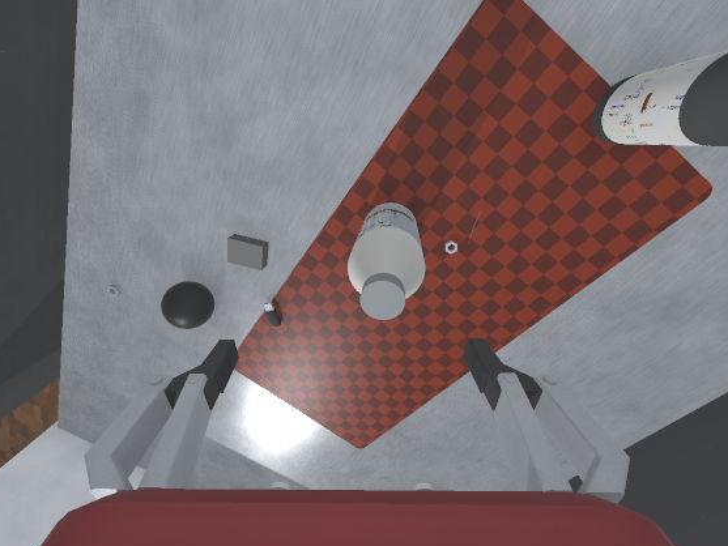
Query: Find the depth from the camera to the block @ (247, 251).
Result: 0.367 meters
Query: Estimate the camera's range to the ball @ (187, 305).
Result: 0.363 meters
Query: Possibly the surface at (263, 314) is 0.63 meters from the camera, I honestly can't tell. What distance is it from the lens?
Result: 0.424 meters
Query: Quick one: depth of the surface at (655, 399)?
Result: 0.418 meters
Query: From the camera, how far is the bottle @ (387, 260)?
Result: 0.216 meters
